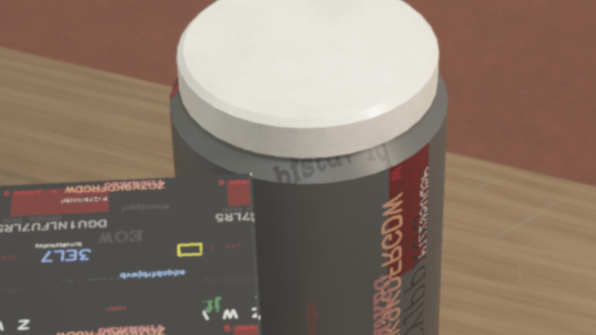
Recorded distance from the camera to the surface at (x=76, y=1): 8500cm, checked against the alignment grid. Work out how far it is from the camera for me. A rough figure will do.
Roughly 203cm. The 8500cm figure must have the wrong number or unit.
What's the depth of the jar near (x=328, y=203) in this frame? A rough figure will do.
56cm.
